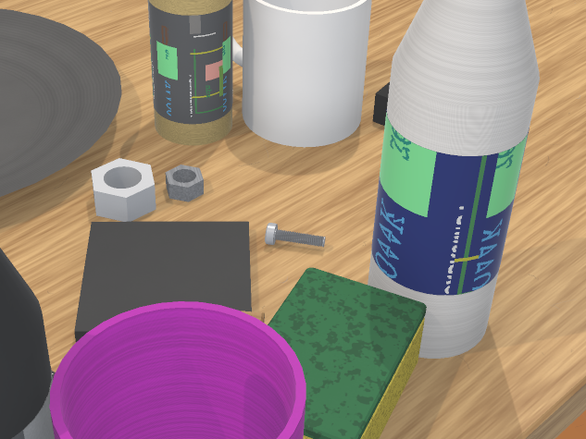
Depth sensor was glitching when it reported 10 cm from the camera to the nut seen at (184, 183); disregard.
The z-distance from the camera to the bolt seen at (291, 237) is 54.5 cm.
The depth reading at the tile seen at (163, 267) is 52.2 cm.
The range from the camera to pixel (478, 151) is 41.7 cm.
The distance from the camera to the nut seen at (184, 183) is 57.3 cm.
